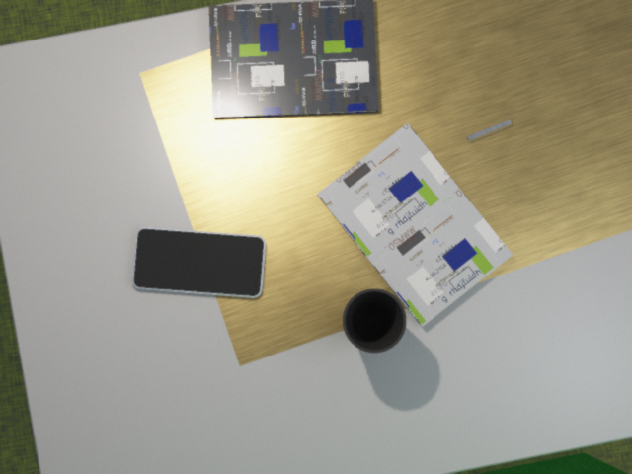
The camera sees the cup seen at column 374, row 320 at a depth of 1.33 m.
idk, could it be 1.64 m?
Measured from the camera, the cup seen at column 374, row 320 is 1.33 m away.
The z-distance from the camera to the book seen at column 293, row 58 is 1.34 m.
